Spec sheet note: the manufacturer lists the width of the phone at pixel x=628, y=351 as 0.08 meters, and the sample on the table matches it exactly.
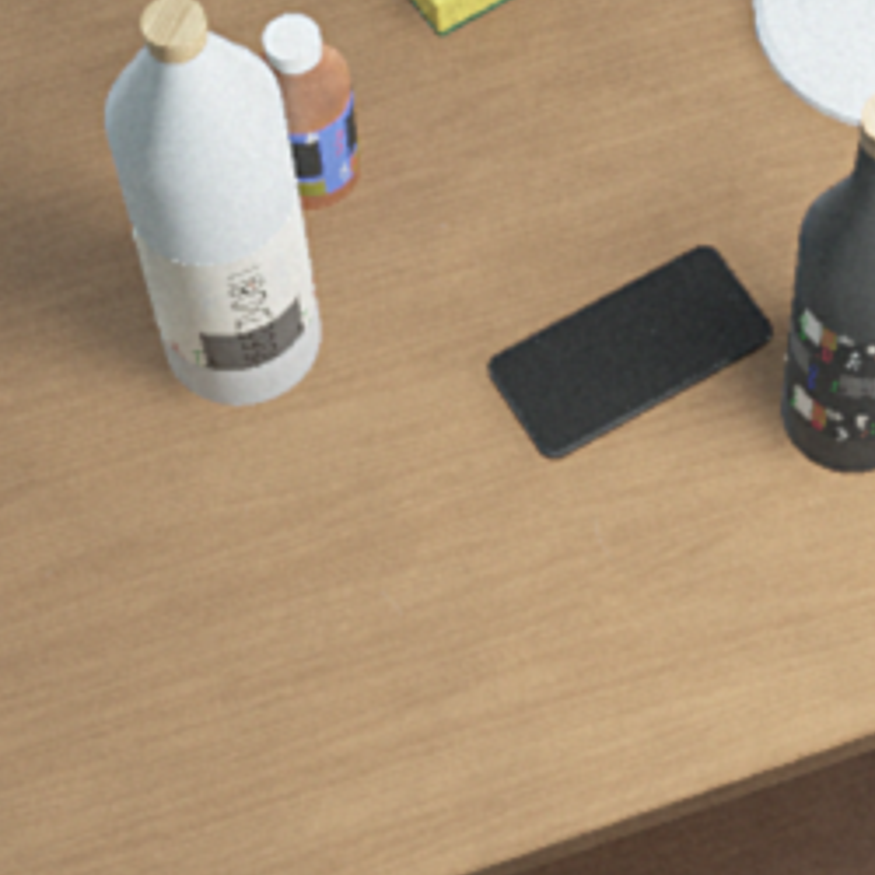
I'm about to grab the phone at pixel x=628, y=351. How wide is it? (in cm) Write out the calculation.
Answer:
Actual span ≈ 8.0 cm, as given
So the width is 8.0 cm.
